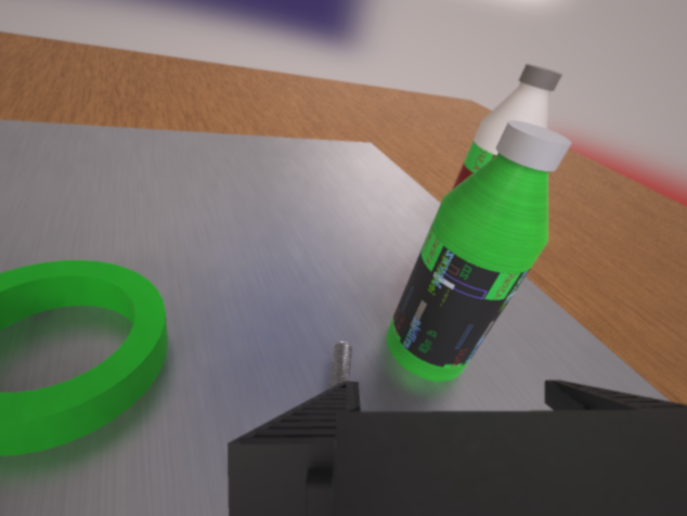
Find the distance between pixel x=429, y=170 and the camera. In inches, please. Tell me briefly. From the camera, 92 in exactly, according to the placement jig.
The depth is 92 in.
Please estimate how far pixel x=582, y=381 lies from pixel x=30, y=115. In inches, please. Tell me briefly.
Straight line: 92.5 in.
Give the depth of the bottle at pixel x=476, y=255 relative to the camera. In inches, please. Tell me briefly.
It's 6.1 in away.
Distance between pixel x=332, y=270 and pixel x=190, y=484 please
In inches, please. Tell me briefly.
Straight line: 6 in.
